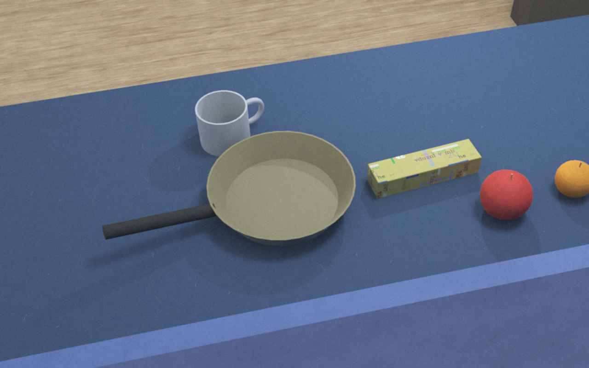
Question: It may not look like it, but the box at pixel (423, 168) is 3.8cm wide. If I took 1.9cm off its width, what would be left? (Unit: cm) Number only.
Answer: 1.9

